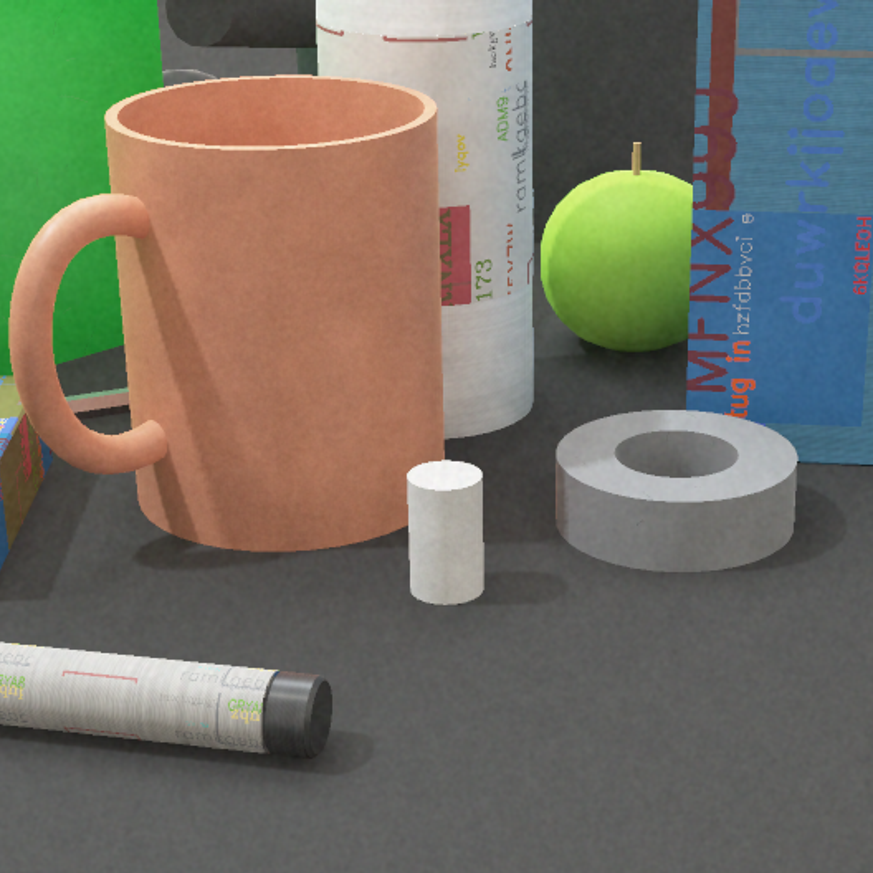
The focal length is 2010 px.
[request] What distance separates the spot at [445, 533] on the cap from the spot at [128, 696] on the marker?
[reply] About 92 millimeters
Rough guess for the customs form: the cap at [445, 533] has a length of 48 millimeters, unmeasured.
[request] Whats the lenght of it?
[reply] About 34 millimeters
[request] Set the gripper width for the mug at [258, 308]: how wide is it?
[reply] About 108 millimeters
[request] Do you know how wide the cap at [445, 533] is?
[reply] About 17 millimeters
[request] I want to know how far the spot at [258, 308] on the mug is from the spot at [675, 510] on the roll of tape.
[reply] About 112 millimeters
